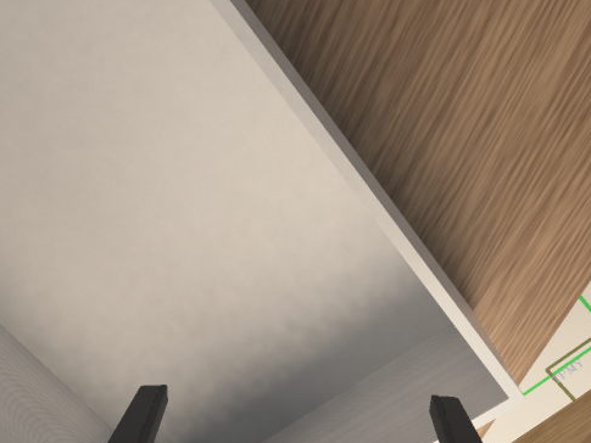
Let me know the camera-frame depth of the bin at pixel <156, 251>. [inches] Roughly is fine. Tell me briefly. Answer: Maybe 11 inches.
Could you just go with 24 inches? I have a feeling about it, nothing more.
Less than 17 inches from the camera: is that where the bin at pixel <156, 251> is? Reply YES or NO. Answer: YES
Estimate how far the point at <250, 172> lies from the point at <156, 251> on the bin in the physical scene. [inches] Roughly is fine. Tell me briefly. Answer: My estimate is 2 inches.
